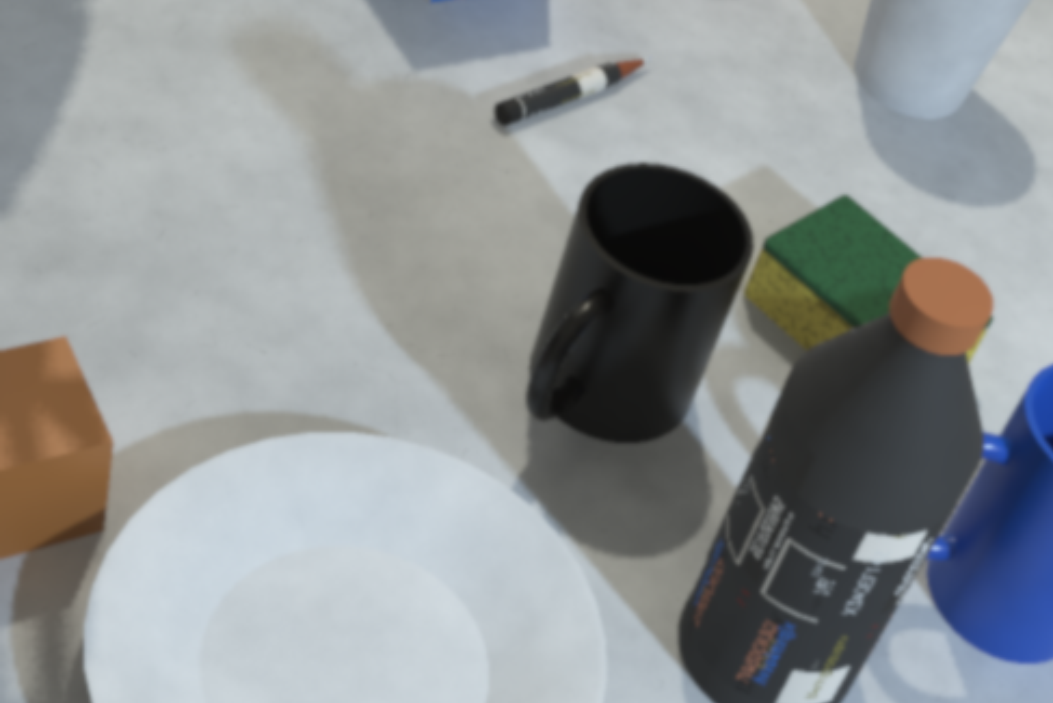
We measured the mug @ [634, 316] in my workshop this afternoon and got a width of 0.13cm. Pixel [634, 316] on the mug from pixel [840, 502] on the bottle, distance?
Approximately 14.4cm.
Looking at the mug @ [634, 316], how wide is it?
0.13cm can't be right. It looks like about 6.8cm.
